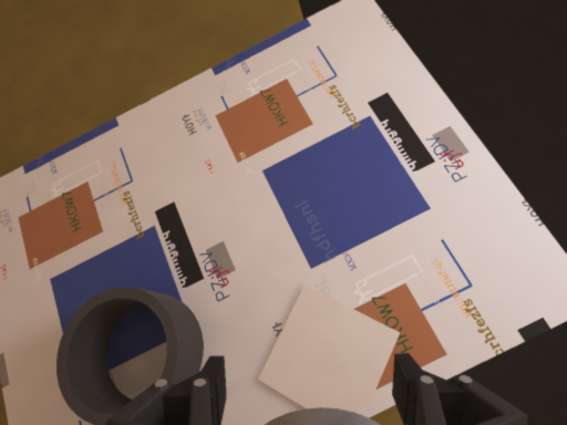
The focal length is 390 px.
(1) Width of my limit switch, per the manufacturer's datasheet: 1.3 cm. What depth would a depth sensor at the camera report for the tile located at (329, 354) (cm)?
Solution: 28.9 cm.
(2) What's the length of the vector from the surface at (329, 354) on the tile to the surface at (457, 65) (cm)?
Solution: 110.2 cm.
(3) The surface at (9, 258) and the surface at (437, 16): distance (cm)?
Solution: 127.7 cm.
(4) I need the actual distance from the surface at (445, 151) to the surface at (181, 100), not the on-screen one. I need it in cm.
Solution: 25 cm.
